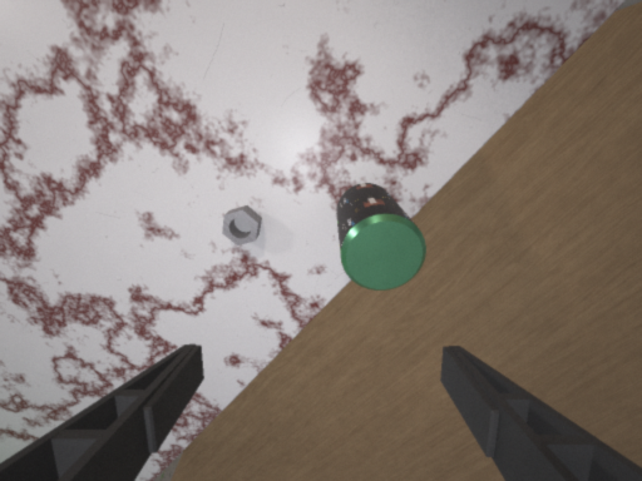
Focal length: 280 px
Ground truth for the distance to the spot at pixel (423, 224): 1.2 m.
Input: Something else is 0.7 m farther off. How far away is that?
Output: 1.9 m.
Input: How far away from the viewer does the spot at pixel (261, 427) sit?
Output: 1.737 m.
